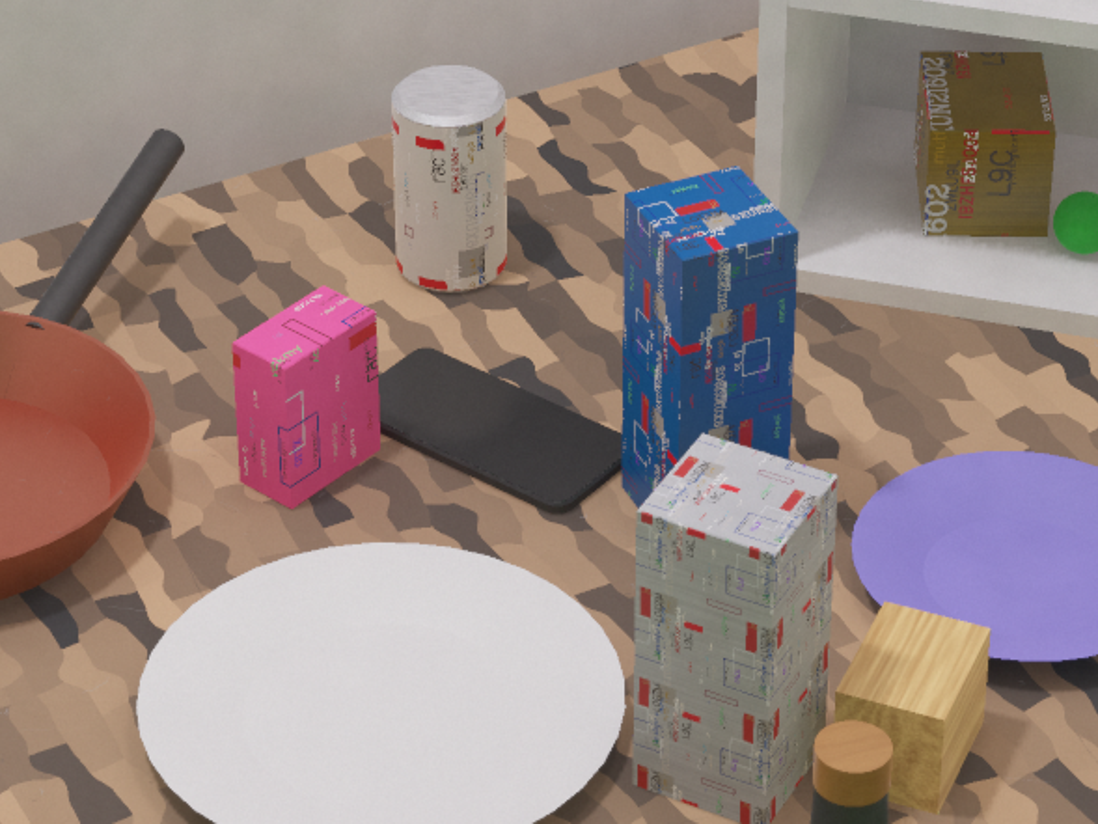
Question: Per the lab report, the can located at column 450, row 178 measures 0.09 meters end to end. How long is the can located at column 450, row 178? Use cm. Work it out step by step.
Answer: True size = 9.0 cm (your figure)
No estimate is needed, so the answer is 9.0 cm.
